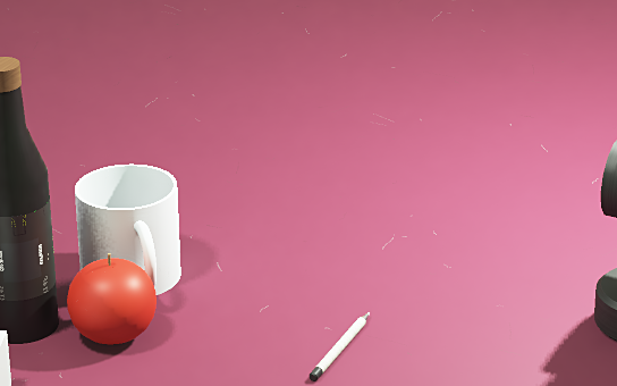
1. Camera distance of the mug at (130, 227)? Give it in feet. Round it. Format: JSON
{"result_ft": 5}
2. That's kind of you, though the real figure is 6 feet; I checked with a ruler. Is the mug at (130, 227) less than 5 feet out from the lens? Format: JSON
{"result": false}
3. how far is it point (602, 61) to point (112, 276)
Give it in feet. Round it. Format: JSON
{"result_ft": 3}
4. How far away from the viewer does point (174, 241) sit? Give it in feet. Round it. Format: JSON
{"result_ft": 6}
